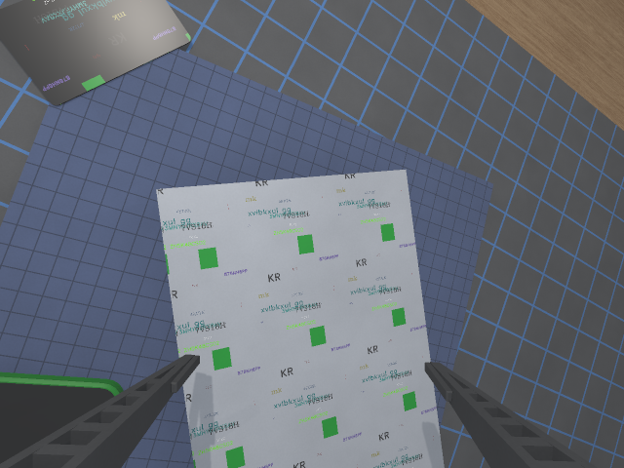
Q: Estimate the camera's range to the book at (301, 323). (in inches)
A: 6.4 inches
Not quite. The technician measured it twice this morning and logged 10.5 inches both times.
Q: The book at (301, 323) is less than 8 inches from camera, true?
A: no
